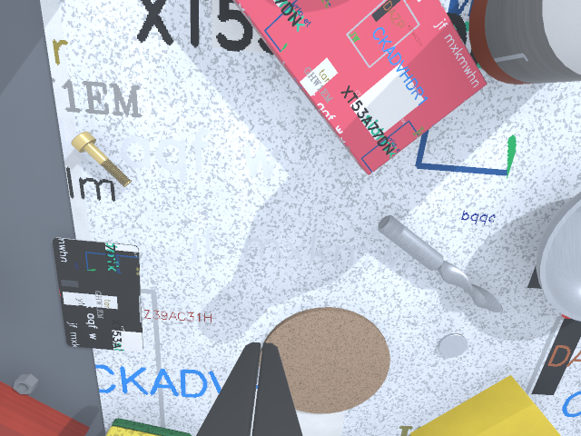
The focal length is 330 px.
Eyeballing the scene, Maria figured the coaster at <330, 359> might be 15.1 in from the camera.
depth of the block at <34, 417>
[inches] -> I'd say 9.8 in.
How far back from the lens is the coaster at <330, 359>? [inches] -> Estimated at 9.5 in.
